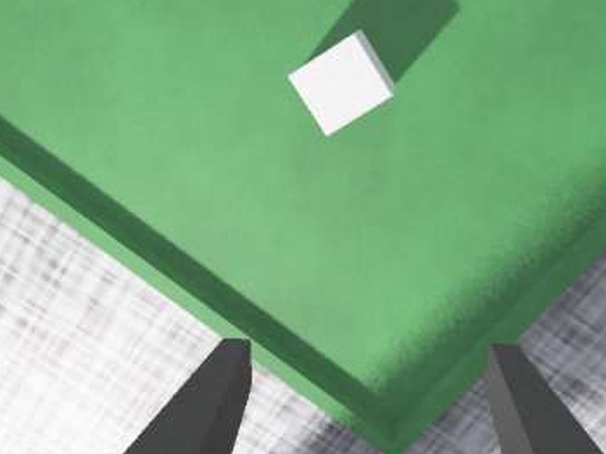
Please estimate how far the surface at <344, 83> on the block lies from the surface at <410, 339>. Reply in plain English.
A straight line from the surface at <344, 83> on the block to the surface at <410, 339> would be 11.9 cm long.
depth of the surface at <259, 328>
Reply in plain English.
The surface at <259, 328> sits 30 cm from the camera.
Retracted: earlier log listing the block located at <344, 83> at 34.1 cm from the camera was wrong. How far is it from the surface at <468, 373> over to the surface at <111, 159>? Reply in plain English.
A string stretched from the surface at <468, 373> to the surface at <111, 159> would measure 17.2 cm.
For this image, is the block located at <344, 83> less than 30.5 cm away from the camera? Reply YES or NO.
YES
